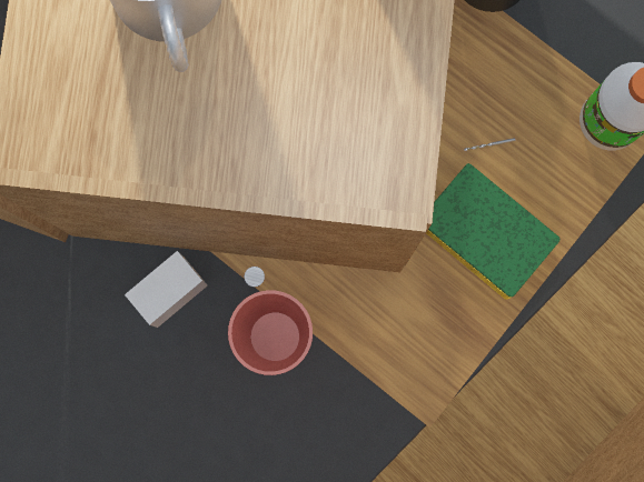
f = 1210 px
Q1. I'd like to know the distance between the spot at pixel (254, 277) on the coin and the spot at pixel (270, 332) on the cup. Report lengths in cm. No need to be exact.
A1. around 6 cm

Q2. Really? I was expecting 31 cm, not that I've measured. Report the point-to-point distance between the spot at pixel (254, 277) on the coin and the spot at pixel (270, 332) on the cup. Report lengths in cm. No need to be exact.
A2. around 6 cm

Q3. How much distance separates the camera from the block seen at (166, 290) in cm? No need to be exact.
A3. around 110 cm

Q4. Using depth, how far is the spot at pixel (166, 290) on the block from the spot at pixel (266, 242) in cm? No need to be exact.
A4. around 13 cm

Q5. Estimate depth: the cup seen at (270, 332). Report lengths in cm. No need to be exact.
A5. around 115 cm

